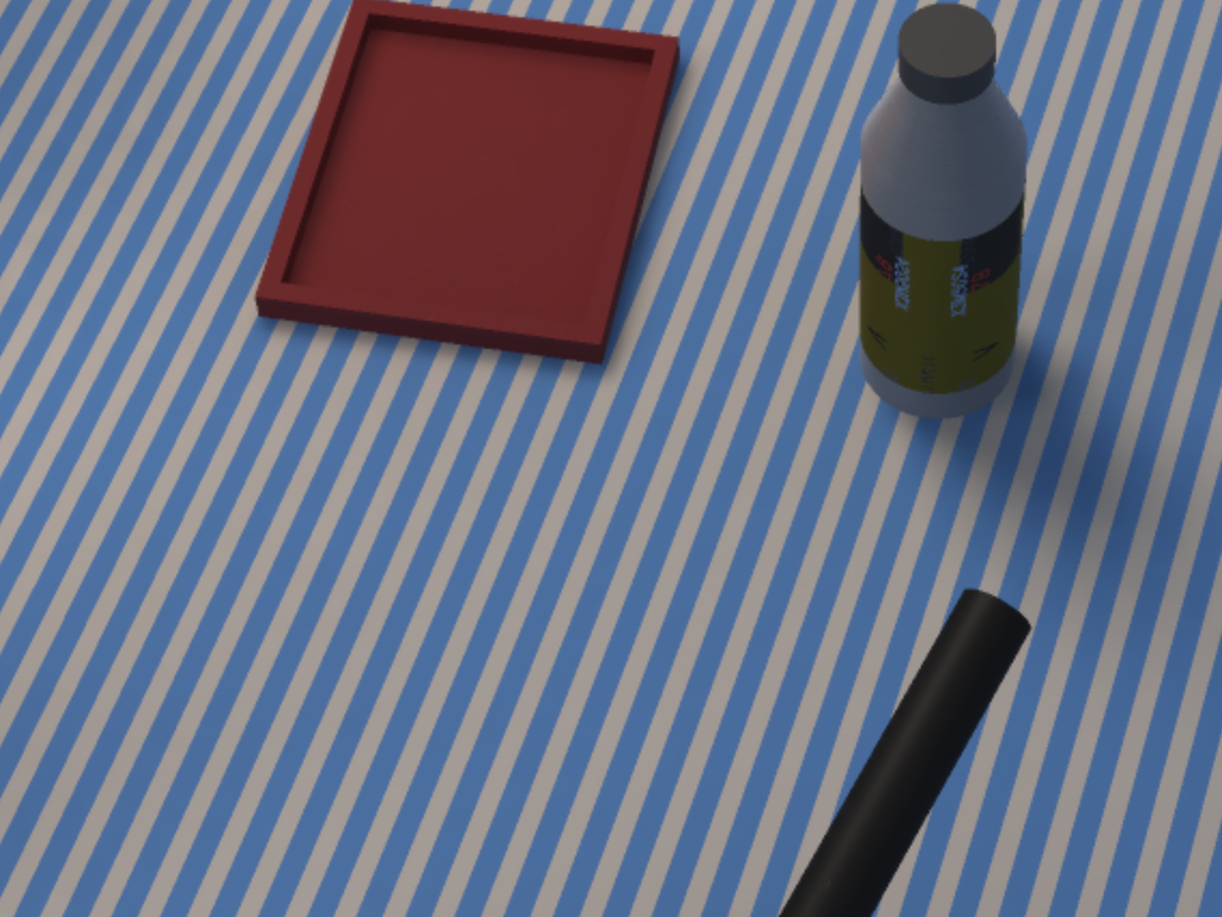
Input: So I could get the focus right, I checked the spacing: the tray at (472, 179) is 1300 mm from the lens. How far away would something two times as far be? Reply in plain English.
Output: That would be 2600 mm.
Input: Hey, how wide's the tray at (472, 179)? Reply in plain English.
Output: The width of the tray at (472, 179) is 124 mm.
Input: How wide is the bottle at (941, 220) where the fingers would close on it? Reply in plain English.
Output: Measured across, the bottle at (941, 220) comes to 52 mm.
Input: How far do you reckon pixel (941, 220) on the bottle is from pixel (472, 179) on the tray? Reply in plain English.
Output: The distance from pixel (941, 220) on the bottle to pixel (472, 179) on the tray is 221 mm.
